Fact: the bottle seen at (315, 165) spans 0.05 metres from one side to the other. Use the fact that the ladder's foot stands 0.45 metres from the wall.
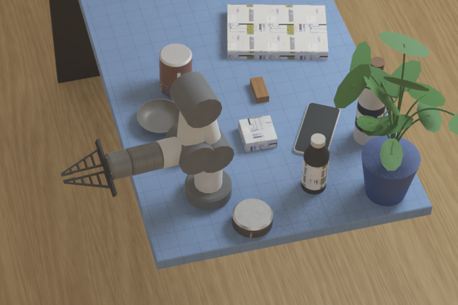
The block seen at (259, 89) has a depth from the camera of 2.9 metres.
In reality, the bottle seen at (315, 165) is 0.05 metres wide.
